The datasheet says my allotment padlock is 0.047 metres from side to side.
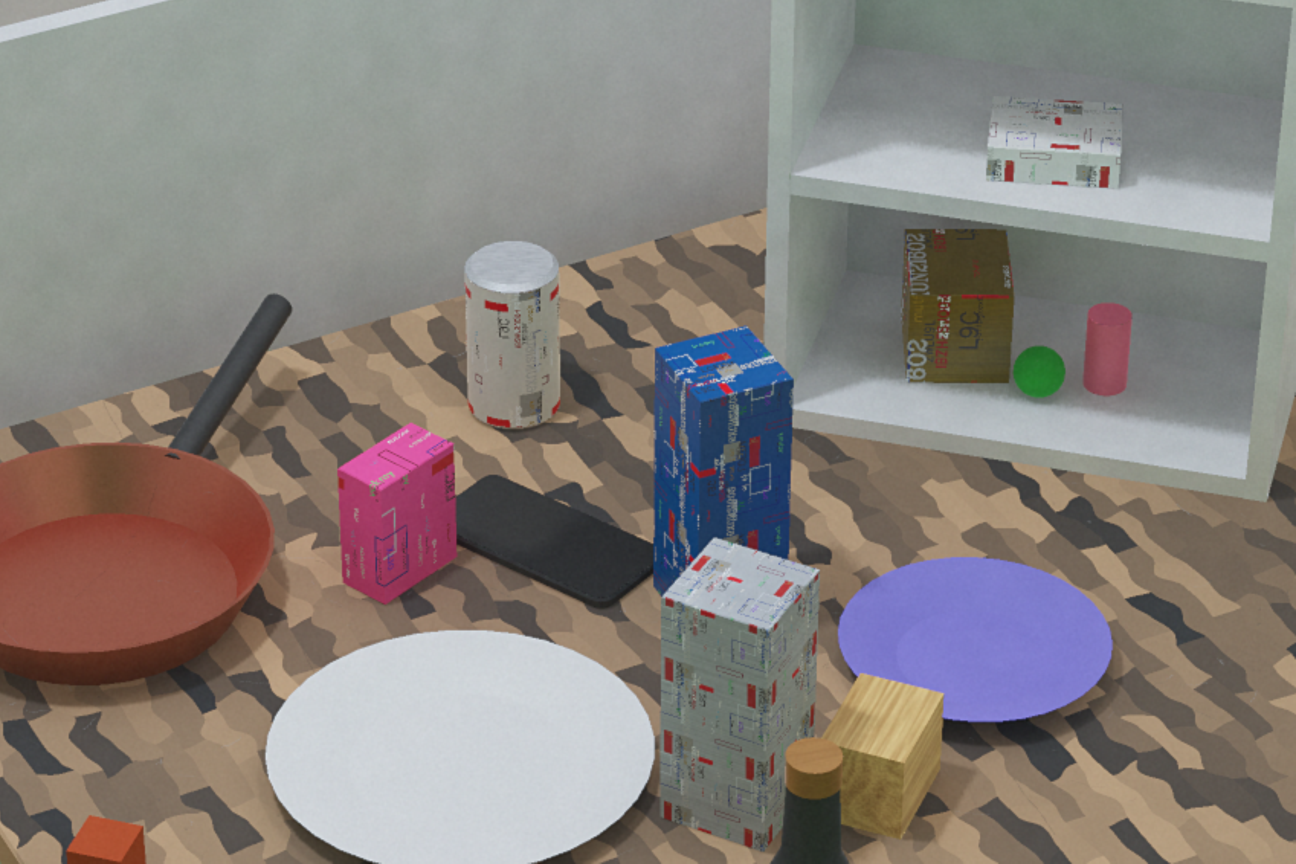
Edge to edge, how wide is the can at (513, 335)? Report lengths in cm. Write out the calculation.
Distance from the camera ≈ 292.6 cm
Opposite edges: (467, 336), (559, 334)
Span in pixels = √((559 − 467)² + (336 − 334)²) = 92 px
Focal length ≈ 4170 px
Physical span = distance from the camera × span in pixels ÷ focal length = 292.6 × 92 ÷ 4170 = 6.5 cm
